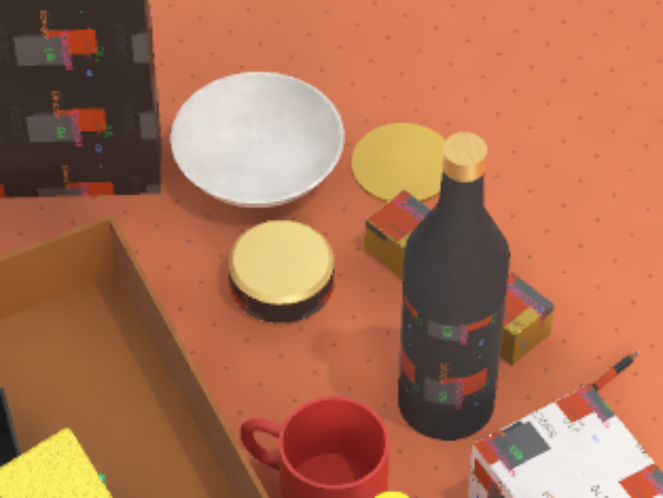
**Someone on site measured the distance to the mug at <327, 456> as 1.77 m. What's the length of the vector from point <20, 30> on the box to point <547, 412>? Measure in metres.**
Straight line: 0.5 m.

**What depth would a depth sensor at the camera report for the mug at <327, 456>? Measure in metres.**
I'll go with the given 1.77 m.

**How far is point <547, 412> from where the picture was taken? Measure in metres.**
Depth: 1.7 m.

